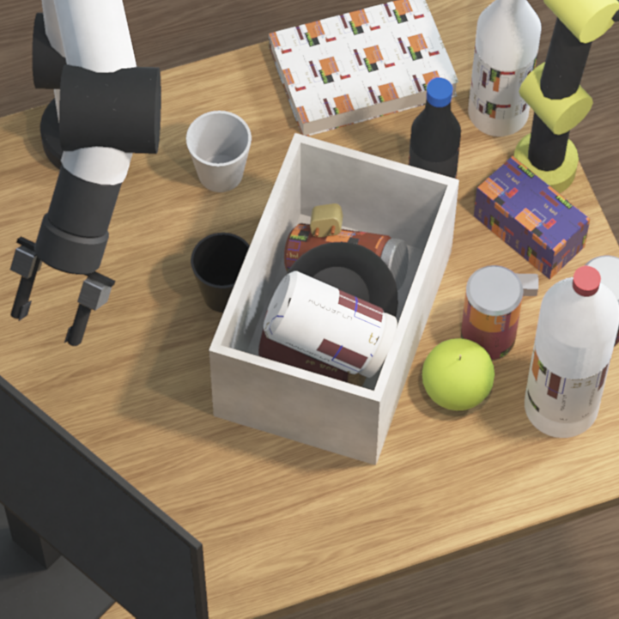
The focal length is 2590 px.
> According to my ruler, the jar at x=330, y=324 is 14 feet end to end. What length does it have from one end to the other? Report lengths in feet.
It looks closer to 0.5 feet, so I'd double-check that 14 feet.
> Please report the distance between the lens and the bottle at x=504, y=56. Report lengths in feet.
Depth: 10.1 feet.
